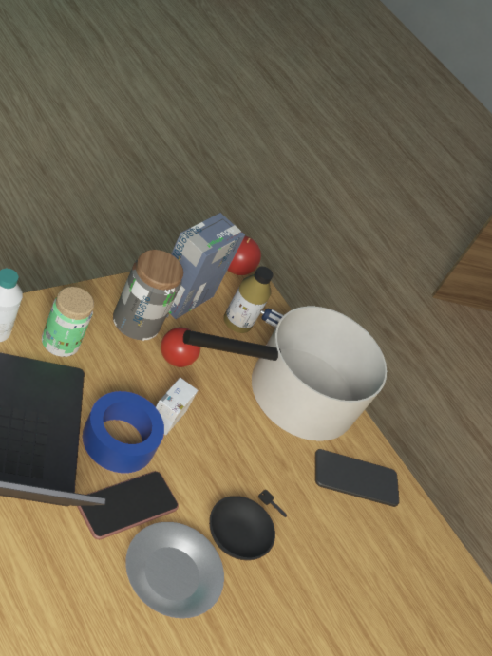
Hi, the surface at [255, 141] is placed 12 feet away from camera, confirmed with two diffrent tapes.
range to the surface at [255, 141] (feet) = 12
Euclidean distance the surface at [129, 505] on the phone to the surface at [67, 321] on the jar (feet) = 1
